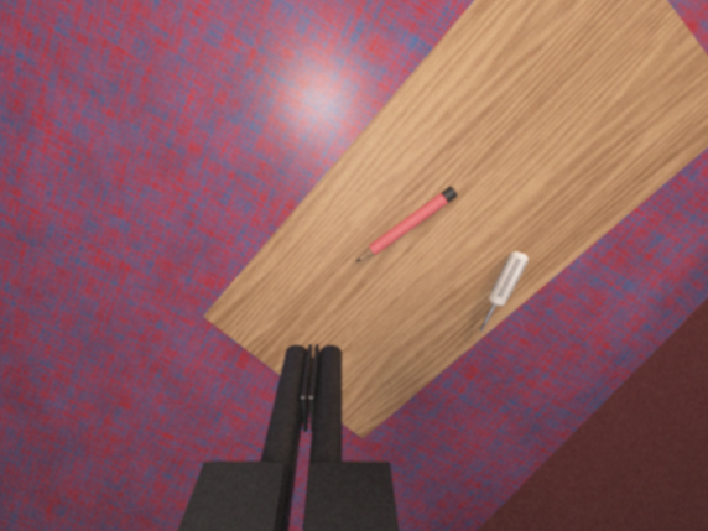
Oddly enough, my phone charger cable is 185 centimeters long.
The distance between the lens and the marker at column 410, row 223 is 31 centimeters.
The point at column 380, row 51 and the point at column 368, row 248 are 18 centimeters apart.
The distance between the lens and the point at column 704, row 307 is 119 centimeters.
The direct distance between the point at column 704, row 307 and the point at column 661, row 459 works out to 69 centimeters.
